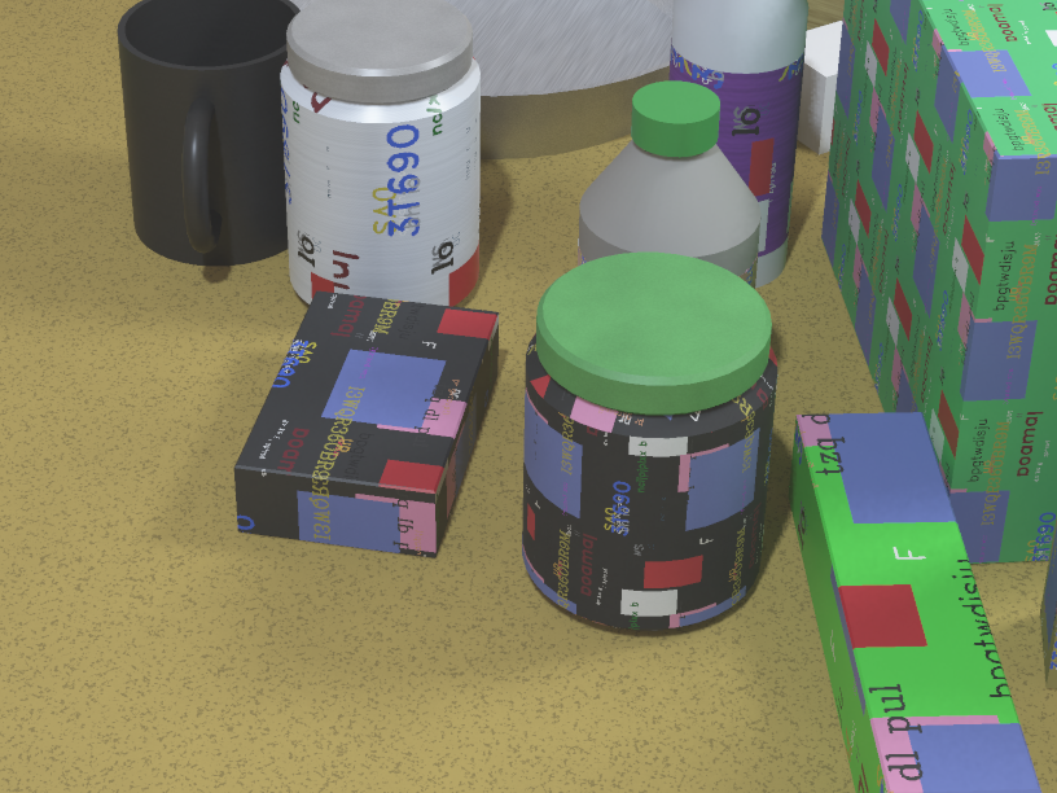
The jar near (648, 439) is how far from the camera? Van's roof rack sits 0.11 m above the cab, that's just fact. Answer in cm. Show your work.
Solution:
Actual size ~ 12.6 cm
Opposite edges: (638, 630), (657, 252)
Size in the image = sqrt((657 - 638)**2 + (630 - 252)**2) = 378 px
Focal length ~ 2460 px
Depth = focal length * actual size / size in the image = 2460 * 12.6 / 378 = 82.0 cm
